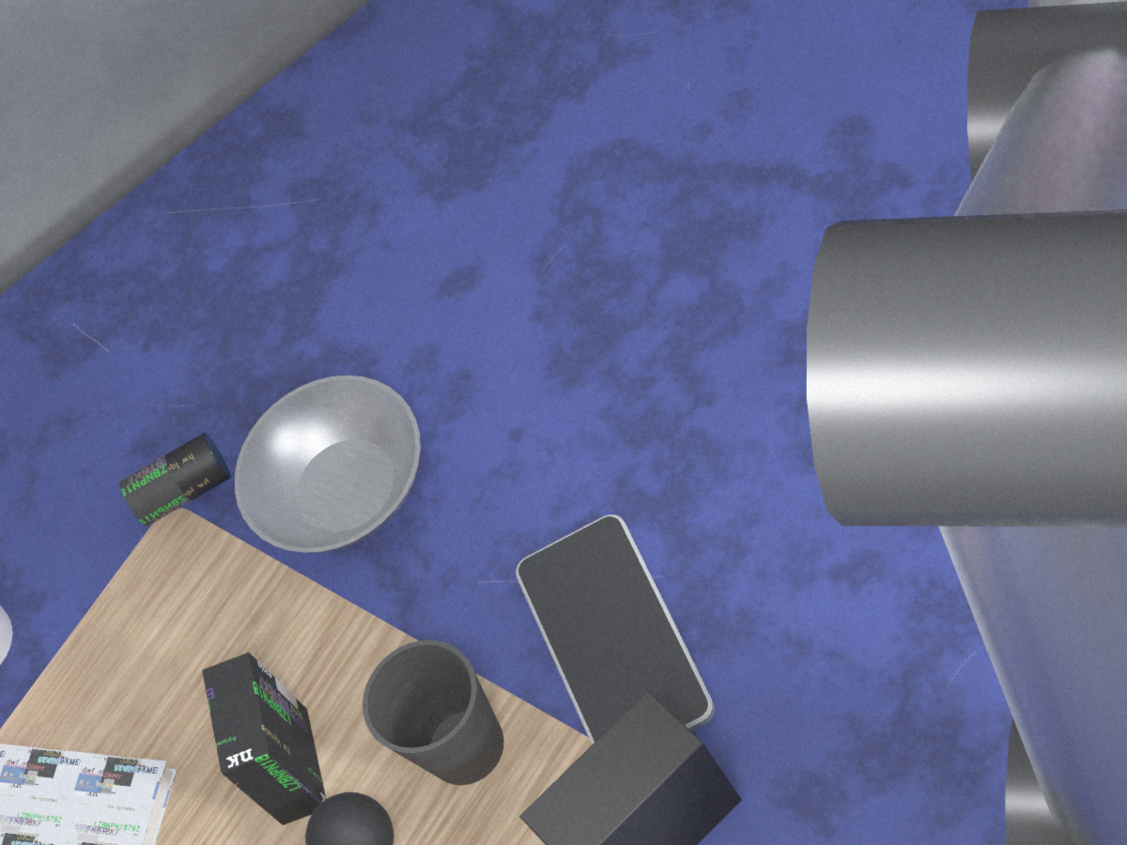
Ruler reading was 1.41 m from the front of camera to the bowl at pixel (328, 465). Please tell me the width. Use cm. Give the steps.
Depth = 141.0 cm, as given
Edge pixels: (258, 534), (398, 394)
Size in the image = √((398 − 258)² + (534 − 394)²) = 198 px
Focal length ≈ 2330 px
Actual size = depth × size in the image ÷ focal length = 141.0 × 198 ÷ 2330 = 12.0 cm
